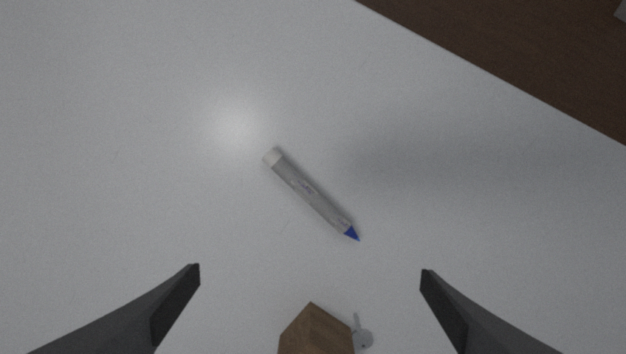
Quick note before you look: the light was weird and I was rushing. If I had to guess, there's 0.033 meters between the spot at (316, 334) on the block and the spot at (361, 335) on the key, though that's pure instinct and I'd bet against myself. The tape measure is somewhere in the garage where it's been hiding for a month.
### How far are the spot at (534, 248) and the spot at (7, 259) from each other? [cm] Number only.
56.3

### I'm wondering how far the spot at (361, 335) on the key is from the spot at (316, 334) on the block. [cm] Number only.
7.6

